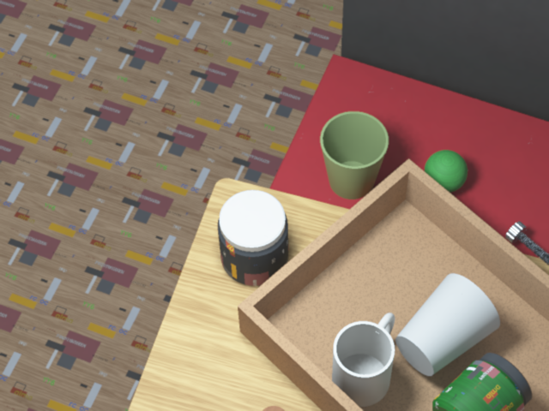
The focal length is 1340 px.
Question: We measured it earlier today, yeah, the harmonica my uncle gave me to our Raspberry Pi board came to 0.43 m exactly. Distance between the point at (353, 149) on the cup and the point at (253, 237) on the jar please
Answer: Approx. 0.23 m

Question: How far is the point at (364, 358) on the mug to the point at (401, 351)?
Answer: Approx. 0.05 m

